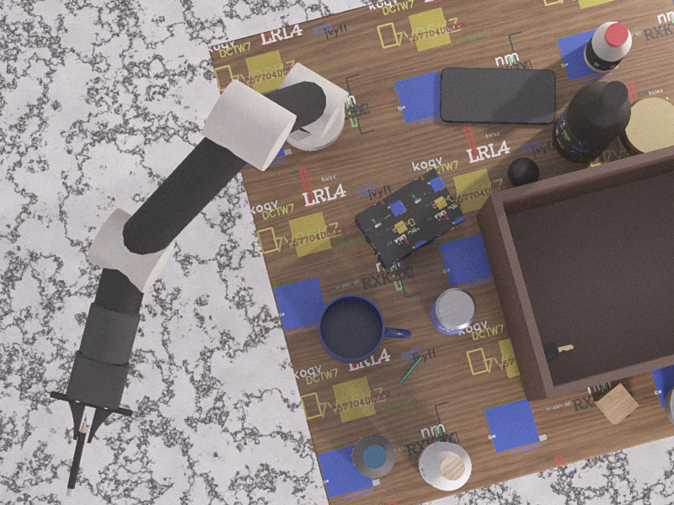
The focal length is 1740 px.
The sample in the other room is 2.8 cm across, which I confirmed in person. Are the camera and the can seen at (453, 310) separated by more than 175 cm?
Yes.

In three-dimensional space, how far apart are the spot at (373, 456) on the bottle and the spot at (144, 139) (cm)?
101

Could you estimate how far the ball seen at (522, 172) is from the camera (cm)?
232

